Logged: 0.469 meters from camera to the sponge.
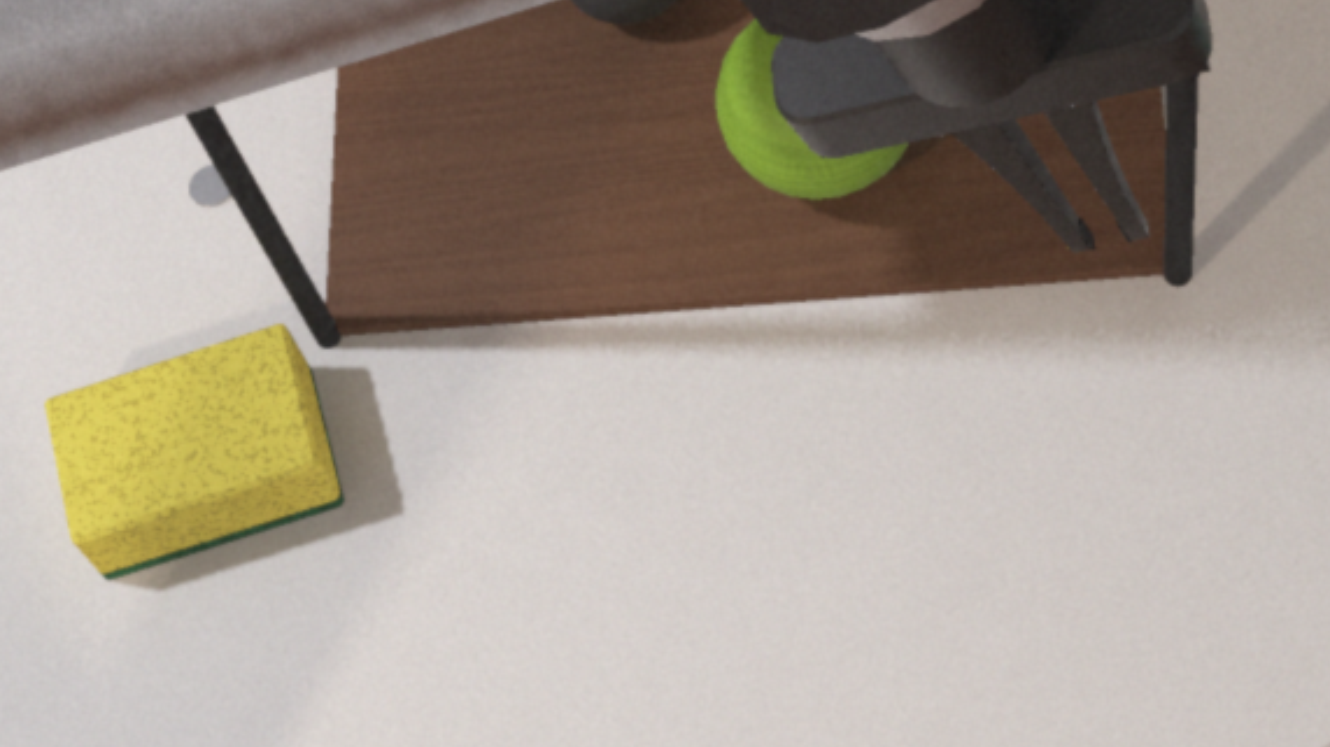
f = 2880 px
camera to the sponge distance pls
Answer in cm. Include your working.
Depth ≈ 46.9 cm (from the question)
No estimate is needed, so the answer is 46.9 cm.
